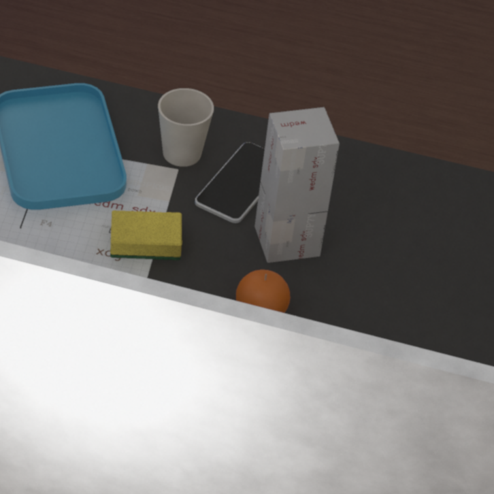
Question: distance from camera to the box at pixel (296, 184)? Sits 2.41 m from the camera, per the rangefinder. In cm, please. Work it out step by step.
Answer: Distance = 241.0 cm (from the question)
There's nothing to calculate: the depth is 241.0 cm.
